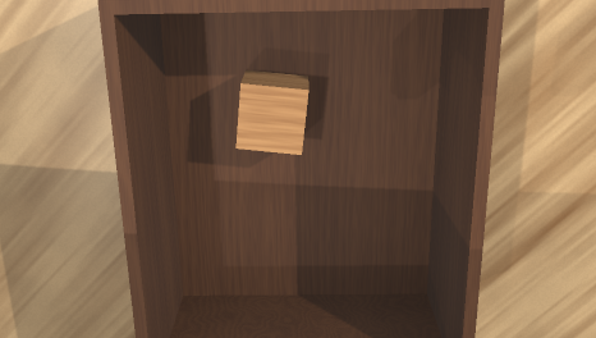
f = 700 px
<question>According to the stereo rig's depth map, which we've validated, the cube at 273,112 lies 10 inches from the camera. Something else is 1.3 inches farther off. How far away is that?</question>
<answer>11.3 inches</answer>
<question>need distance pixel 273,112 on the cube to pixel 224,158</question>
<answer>1.6 inches</answer>
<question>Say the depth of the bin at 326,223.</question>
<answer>11.6 inches</answer>
